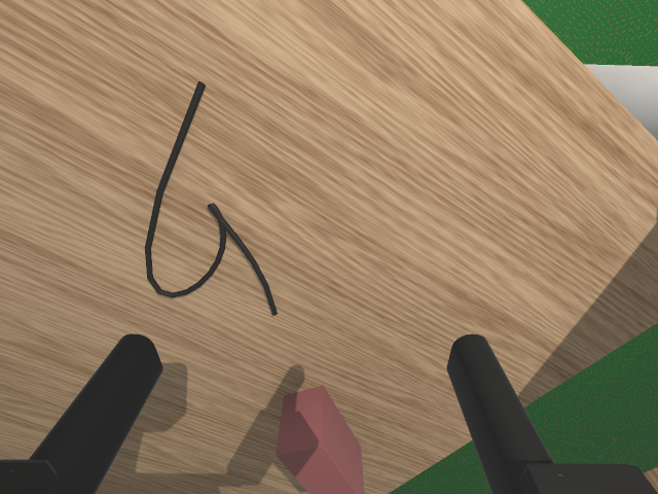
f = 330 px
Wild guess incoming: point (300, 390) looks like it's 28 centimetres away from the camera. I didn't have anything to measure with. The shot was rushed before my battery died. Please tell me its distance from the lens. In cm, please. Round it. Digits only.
30

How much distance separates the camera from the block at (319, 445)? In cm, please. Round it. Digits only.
25

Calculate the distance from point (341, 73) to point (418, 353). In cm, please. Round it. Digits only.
22

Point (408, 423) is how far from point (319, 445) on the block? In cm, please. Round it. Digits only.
12

